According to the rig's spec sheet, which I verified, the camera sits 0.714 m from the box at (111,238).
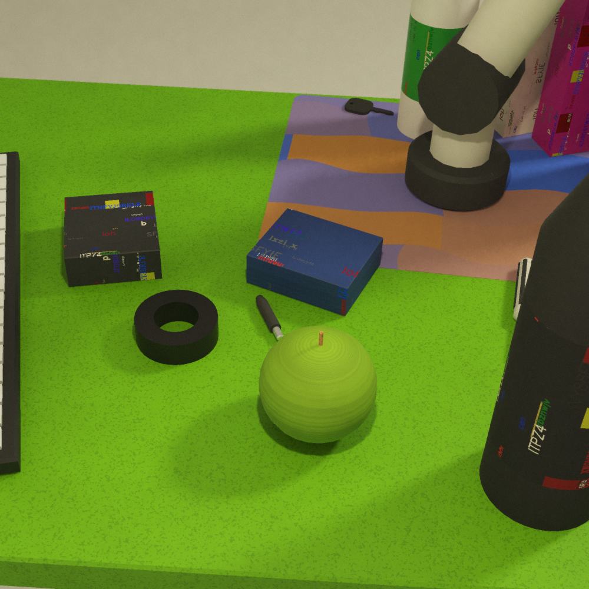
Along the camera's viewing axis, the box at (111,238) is 0.714 m out.
